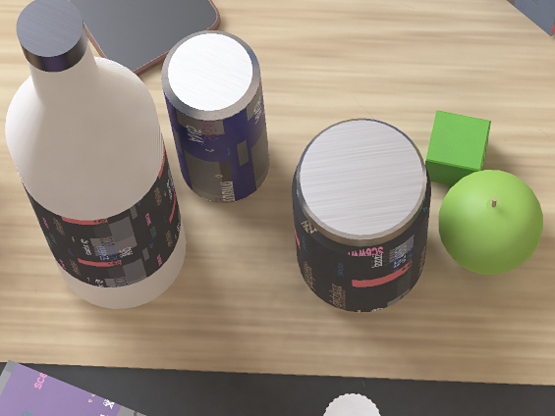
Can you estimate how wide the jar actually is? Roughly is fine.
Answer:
7 centimeters.
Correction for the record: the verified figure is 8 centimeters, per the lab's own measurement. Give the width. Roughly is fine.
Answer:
8 centimeters.
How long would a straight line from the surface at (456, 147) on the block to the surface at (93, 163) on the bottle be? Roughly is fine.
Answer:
29 centimeters.
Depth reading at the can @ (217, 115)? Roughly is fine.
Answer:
123 centimeters.
